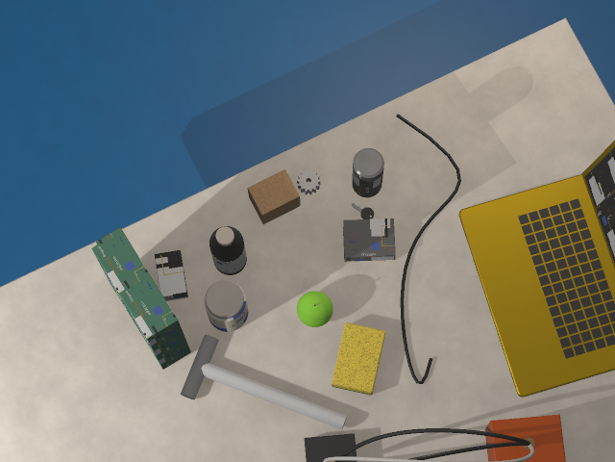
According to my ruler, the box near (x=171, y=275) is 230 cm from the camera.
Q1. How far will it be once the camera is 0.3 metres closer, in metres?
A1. 2 metres.

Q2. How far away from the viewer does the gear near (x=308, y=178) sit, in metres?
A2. Approximately 2.34 metres.

